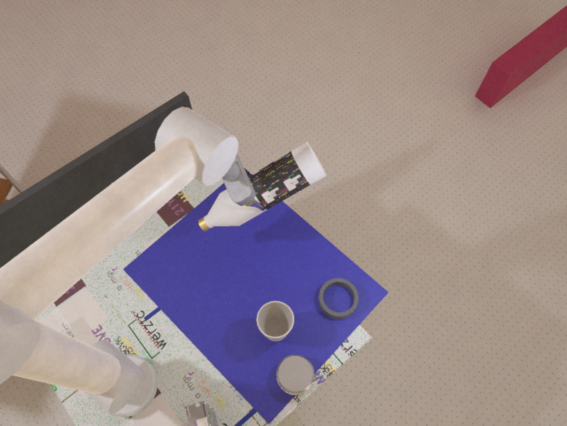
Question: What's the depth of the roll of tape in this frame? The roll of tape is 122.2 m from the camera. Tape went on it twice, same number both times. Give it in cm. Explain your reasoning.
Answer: 122.2 m can't be right, so I'll go by the picture.
Physical span ≈ 9.4 cm
Opposite edges: (319, 298), (358, 298)
Apparent span = 358 − 319 = 39 px
Focal length ≈ 510 px
Depth = focal length × physical span / apparent span = 510 × 9.4 / 39 = 122.9 cm
